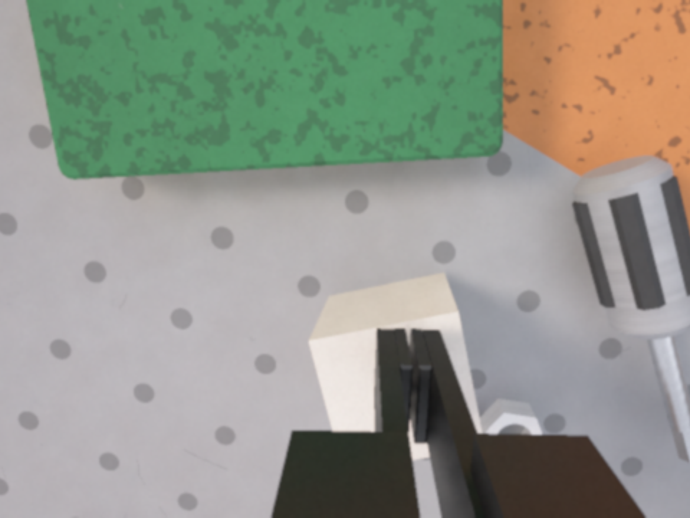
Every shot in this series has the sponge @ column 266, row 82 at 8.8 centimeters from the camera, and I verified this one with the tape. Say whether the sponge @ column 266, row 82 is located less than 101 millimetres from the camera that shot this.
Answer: yes
